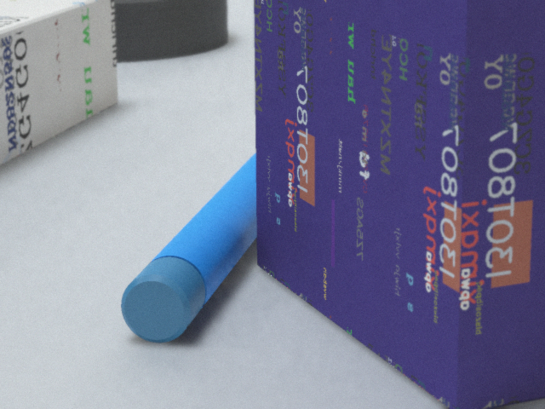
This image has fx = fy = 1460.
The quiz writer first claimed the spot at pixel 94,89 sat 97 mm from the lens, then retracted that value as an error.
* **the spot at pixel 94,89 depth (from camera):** 488 mm
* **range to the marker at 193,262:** 294 mm
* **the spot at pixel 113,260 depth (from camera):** 337 mm
